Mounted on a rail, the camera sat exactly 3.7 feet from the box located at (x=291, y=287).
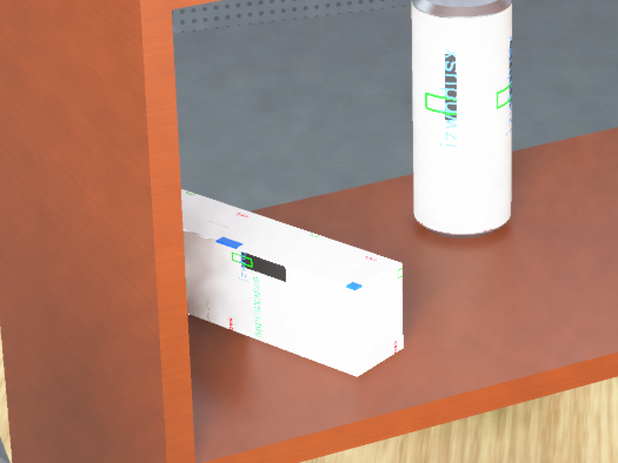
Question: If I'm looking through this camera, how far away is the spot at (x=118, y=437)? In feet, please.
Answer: 3.6 feet

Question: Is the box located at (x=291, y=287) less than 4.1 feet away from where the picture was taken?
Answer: Yep

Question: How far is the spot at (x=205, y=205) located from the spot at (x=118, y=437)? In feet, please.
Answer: 0.4 feet

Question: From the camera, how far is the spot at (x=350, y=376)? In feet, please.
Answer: 3.7 feet

